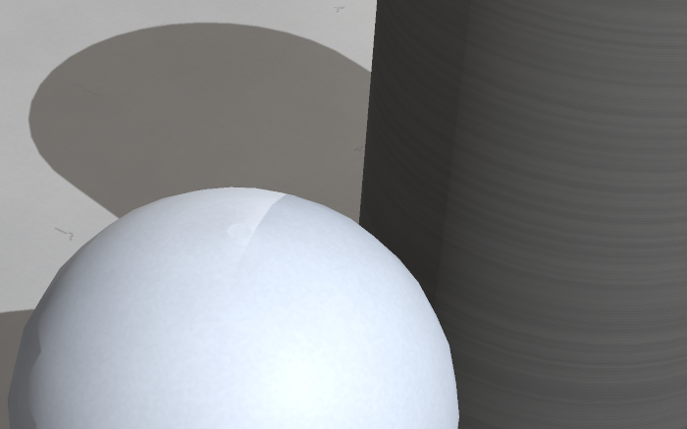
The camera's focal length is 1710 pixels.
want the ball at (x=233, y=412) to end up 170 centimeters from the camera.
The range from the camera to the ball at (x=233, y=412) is 22.2 centimeters.
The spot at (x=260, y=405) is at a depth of 22.3 centimeters.
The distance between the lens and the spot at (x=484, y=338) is 28.1 centimeters.
